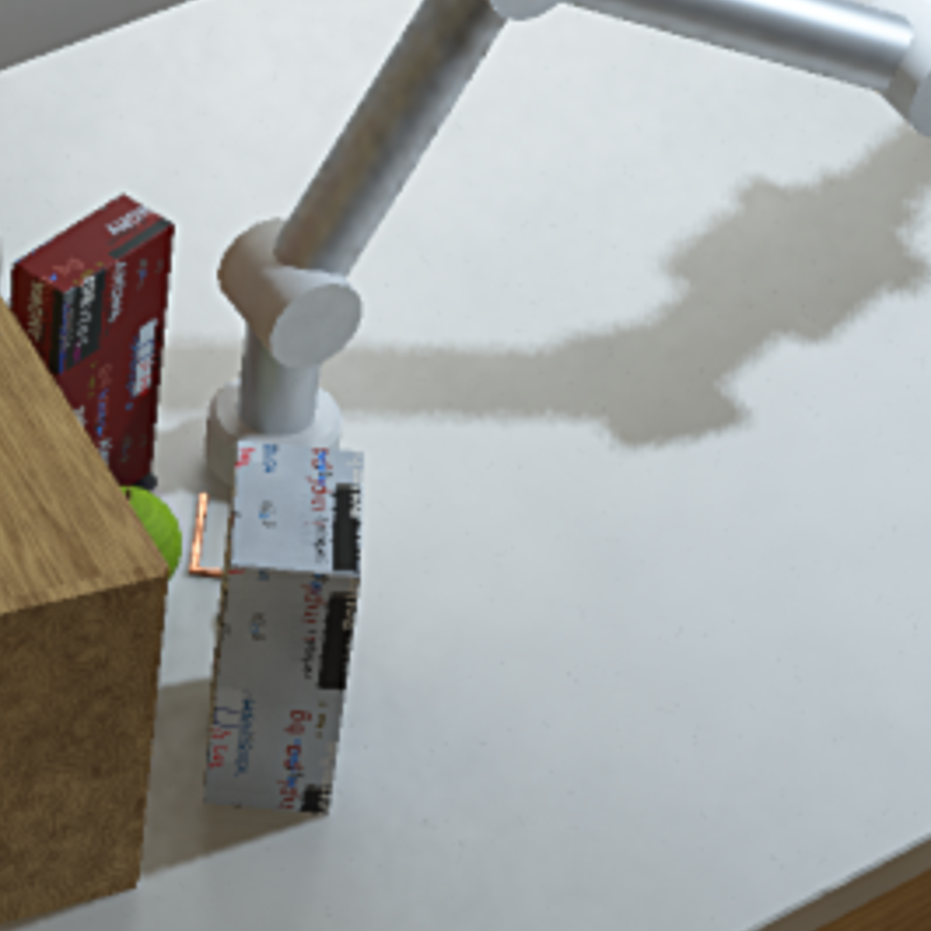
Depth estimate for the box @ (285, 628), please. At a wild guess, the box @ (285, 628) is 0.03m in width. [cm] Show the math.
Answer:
Real span ≈ 6.7 cm
Opposite edges: (217, 620), (353, 634)
Span in the image = √((353 - 217)² + (634 - 620)²) = 137 px
Focal length ≈ 4500 px
Depth = focal length · real span / span in the image = 4500 · 6.7 / 137 = 220.1 cm
